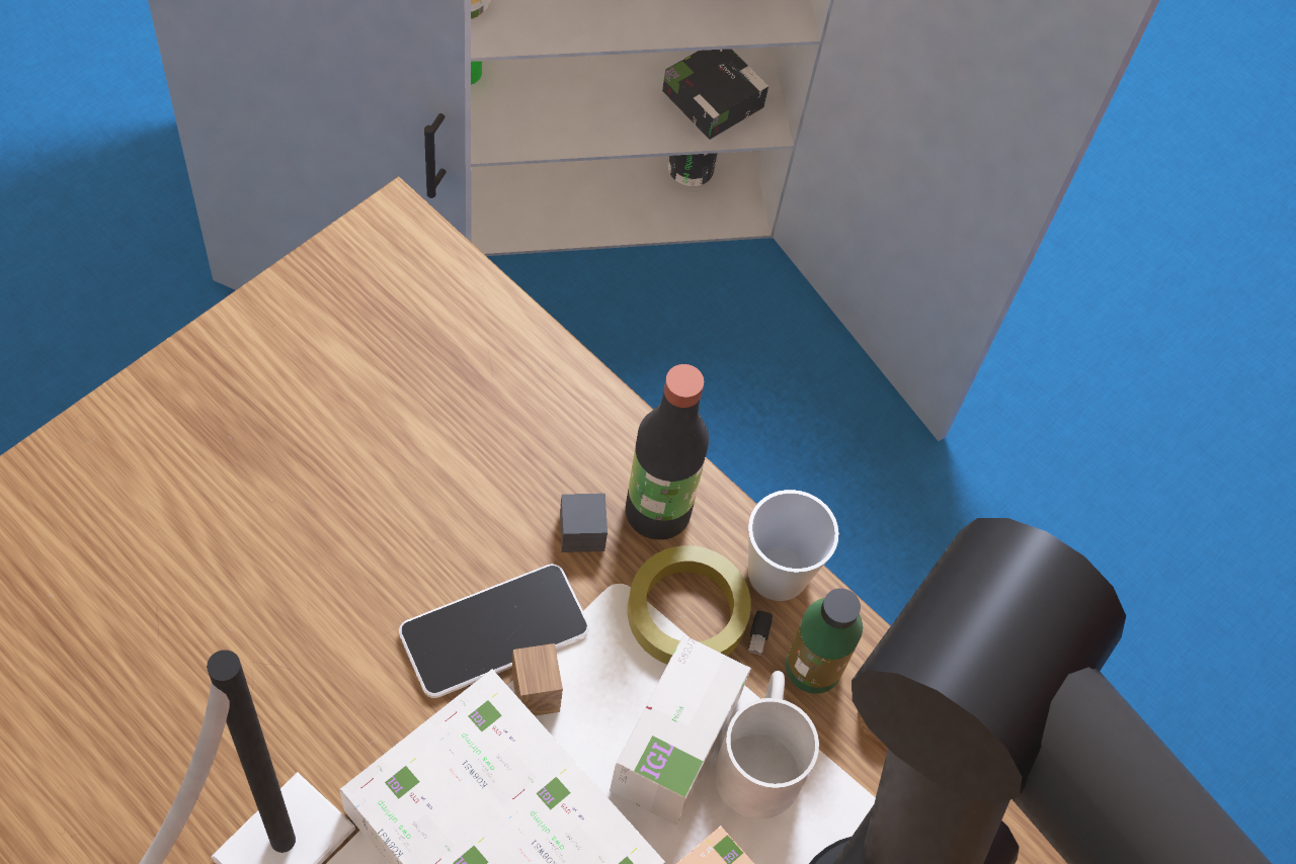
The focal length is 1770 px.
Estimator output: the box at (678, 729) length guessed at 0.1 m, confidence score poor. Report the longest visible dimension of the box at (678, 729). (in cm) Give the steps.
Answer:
Distance ≈ 143.9 cm
Edge pixels: (640, 806), (717, 652)
Apparent span = √((717 - 640)² + (806 - 652)²) = 172 px
Real span = distance · apparent span / focal length = 143.9 · 172 / 1770 = 14.0 cm
